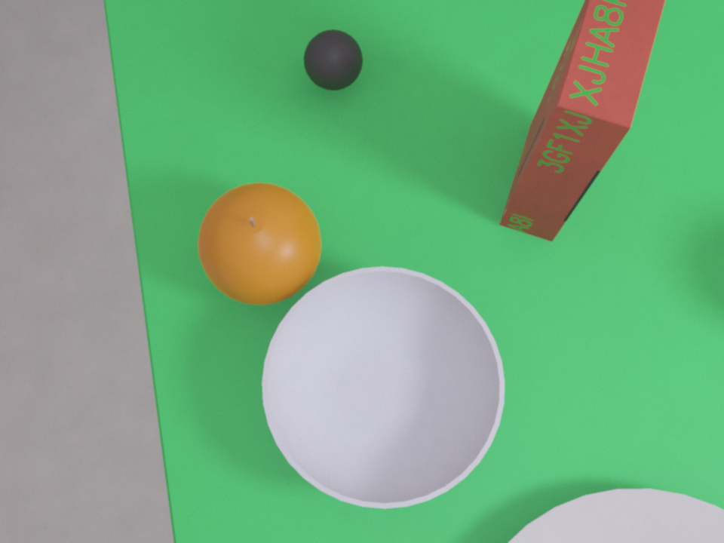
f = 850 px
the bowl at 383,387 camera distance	564mm
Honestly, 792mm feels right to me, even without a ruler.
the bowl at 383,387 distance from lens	564mm
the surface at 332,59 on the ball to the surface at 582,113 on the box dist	221mm
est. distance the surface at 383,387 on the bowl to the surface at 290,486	88mm
